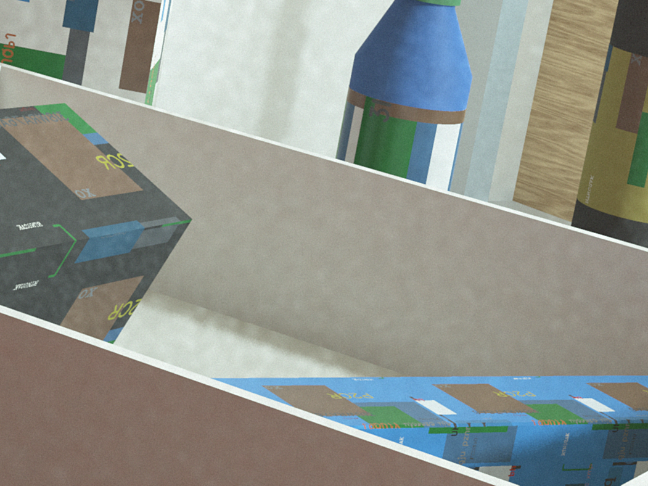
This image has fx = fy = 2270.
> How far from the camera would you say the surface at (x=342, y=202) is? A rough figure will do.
0.87 metres.
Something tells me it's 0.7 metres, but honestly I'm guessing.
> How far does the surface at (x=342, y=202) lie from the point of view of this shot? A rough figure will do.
0.87 metres.
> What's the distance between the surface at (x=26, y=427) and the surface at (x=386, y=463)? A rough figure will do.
0.1 metres.
